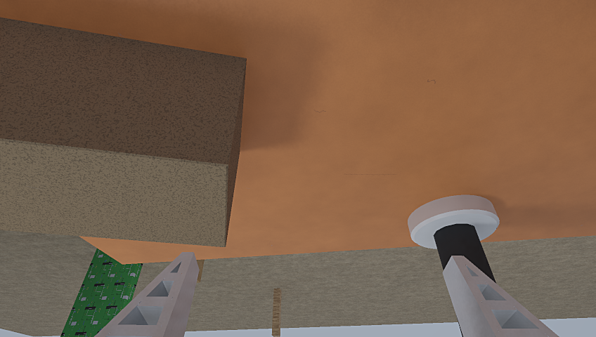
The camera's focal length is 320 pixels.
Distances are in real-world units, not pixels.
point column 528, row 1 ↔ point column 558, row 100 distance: 9 centimeters
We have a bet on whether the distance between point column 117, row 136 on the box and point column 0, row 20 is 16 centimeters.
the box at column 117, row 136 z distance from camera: 14 centimeters
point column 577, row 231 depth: 38 centimeters
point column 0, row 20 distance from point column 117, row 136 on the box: 11 centimeters
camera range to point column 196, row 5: 17 centimeters
